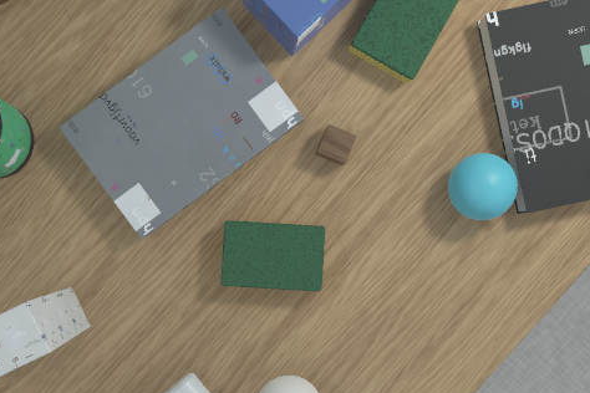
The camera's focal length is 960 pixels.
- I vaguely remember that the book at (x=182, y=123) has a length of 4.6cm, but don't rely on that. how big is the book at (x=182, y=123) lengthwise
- The overall length of the book at (x=182, y=123) works out to 16.9cm.
